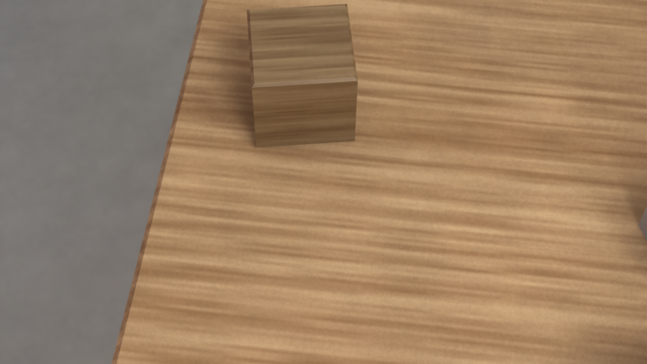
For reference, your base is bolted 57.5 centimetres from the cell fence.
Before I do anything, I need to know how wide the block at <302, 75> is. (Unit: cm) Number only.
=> 3.3
